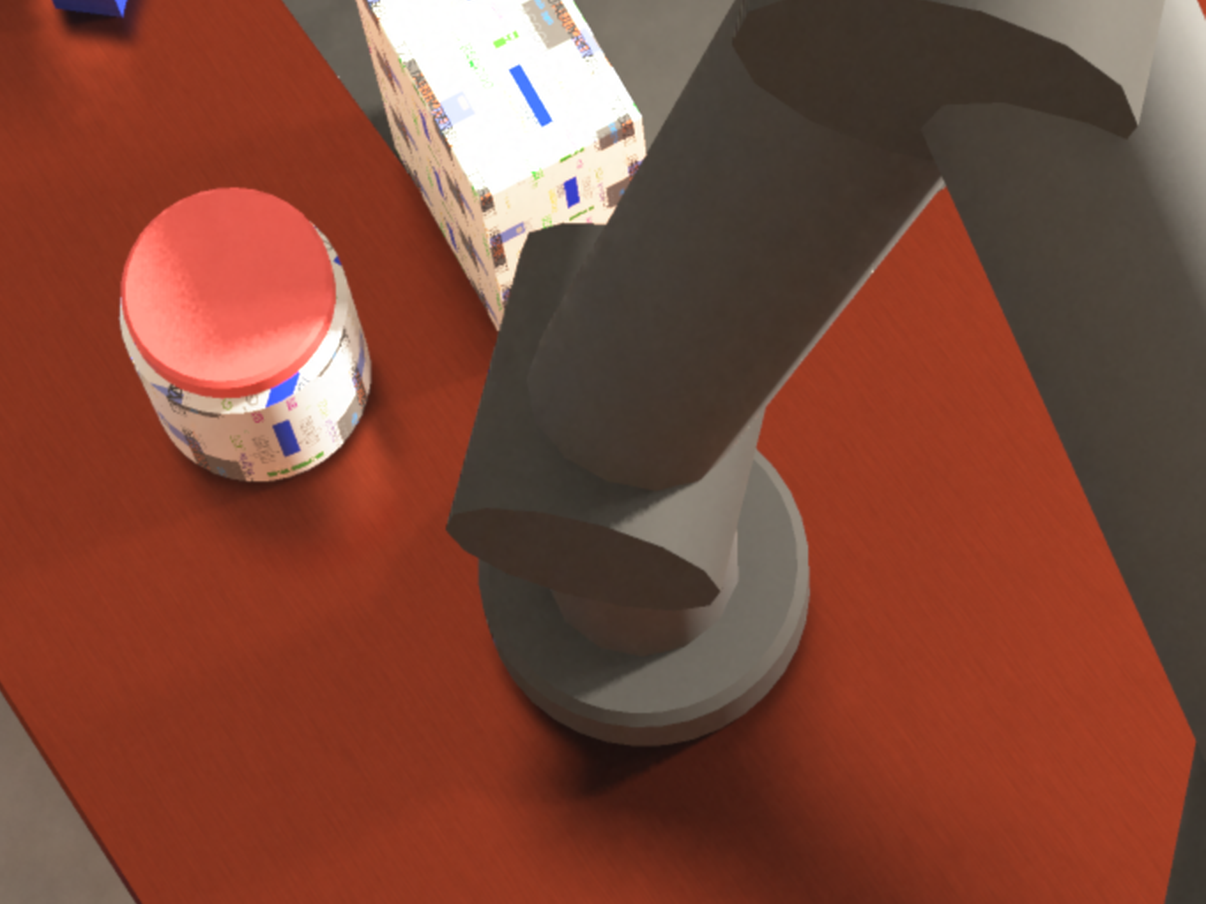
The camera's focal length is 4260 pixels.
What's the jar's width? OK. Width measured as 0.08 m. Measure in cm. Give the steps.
Real size ≈ 8.0 cm, as given
There's nothing to calculate: the width is 8.0 cm.
